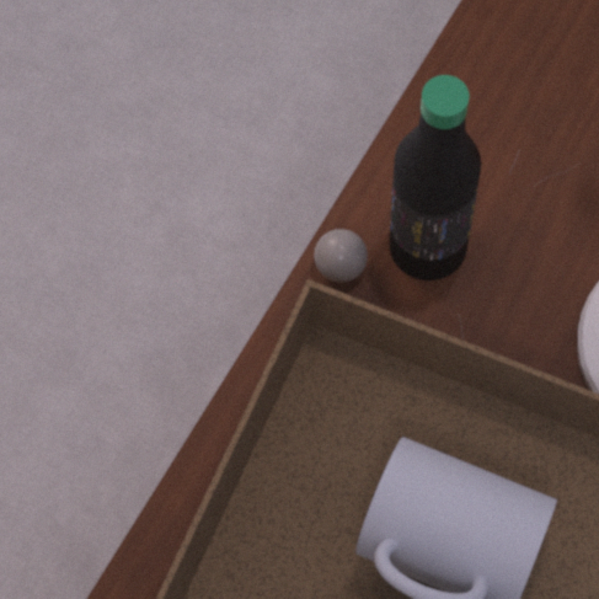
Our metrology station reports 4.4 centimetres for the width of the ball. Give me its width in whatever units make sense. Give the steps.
Physical size = 4.4 cm, as given
There's nothing to calculate: the width is 4.4 cm.
